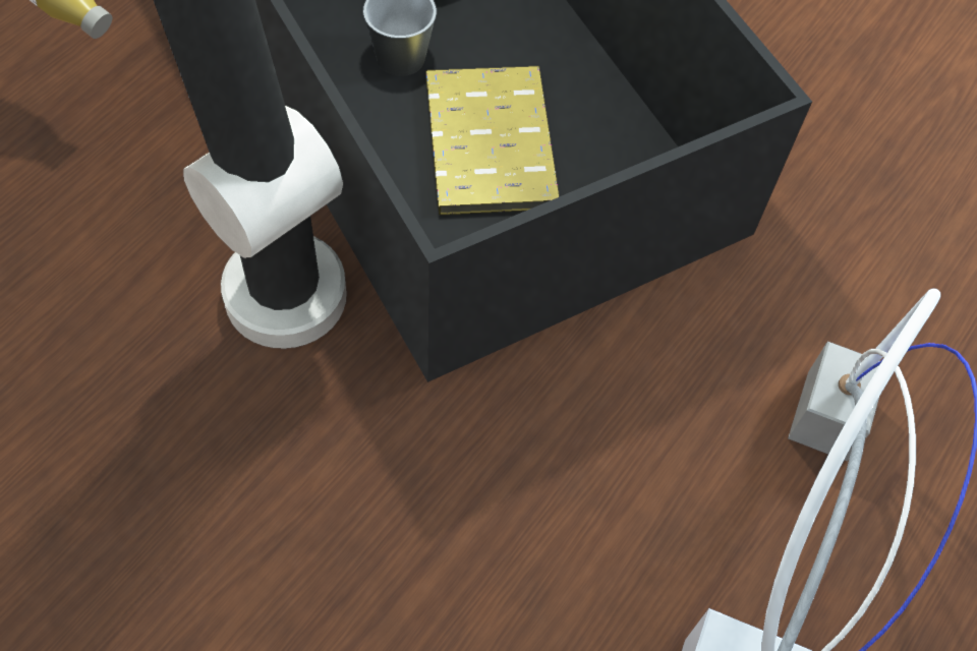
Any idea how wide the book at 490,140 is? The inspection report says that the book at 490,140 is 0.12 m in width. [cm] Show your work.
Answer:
True span ~ 12.0 cm (as stated)
There's nothing to calculate: the width is 12.0 cm.
